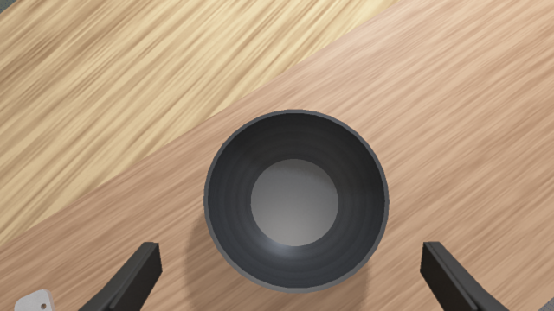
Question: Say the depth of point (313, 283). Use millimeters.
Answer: 213

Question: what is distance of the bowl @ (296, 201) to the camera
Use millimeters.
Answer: 256

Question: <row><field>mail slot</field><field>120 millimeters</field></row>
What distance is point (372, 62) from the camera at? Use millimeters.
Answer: 295

